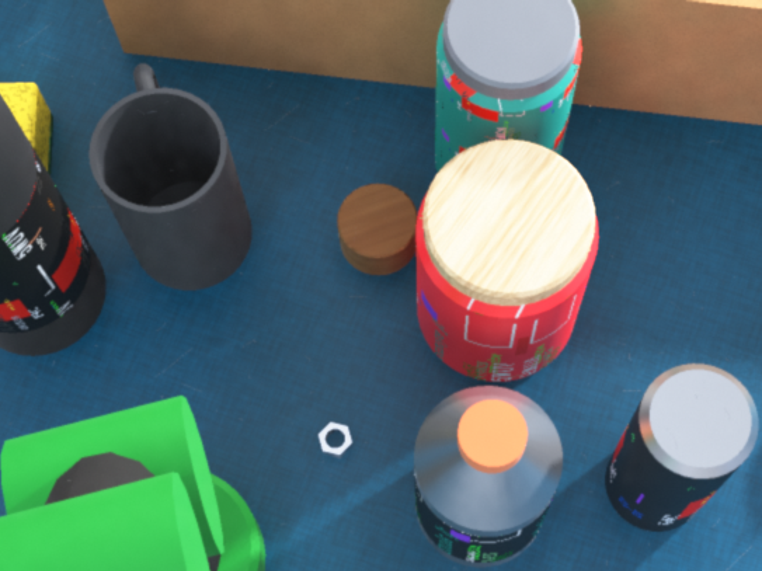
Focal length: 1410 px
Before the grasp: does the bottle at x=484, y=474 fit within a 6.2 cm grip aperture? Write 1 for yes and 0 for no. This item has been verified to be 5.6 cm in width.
1
